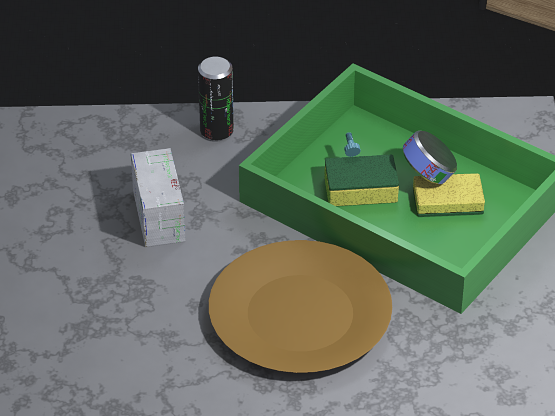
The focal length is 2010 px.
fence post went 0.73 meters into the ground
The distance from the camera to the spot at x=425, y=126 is 3.15 meters.
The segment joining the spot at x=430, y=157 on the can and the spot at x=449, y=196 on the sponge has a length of 0.07 meters.
